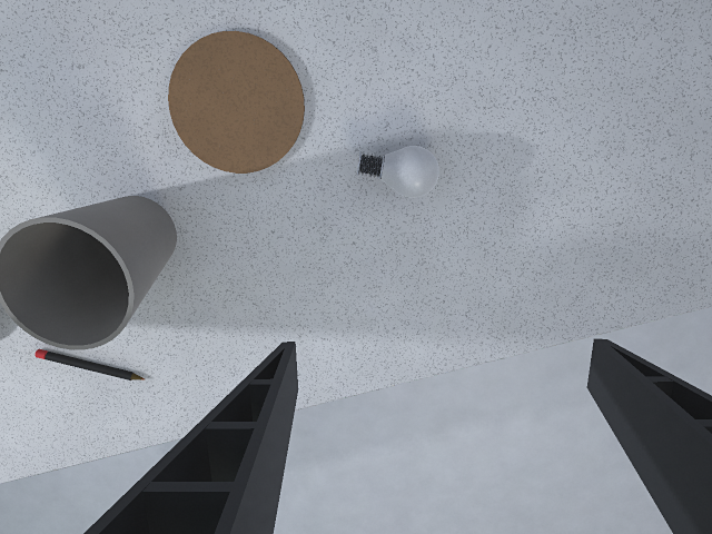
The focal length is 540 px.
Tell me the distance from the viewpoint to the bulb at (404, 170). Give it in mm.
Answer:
355 millimeters
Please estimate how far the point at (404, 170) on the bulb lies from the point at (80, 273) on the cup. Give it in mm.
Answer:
236 millimeters
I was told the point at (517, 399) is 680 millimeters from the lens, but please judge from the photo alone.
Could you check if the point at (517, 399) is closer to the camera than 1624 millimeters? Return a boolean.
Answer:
true
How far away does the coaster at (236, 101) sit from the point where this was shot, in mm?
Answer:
372 millimeters
